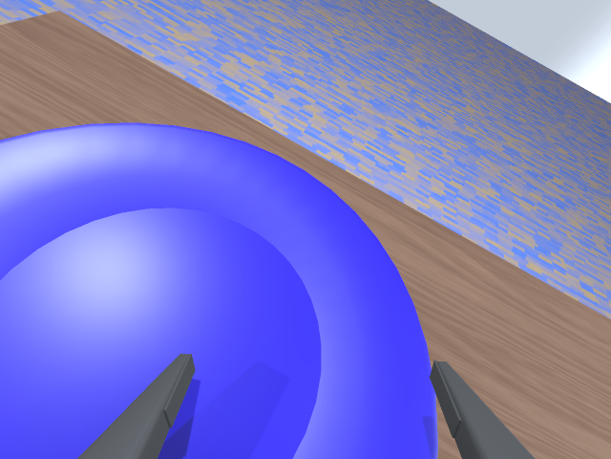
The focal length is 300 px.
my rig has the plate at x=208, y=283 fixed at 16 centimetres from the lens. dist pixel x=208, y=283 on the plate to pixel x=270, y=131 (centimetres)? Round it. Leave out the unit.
15
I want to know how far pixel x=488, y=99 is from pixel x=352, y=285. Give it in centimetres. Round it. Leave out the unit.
273
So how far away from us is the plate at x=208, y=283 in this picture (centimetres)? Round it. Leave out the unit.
16
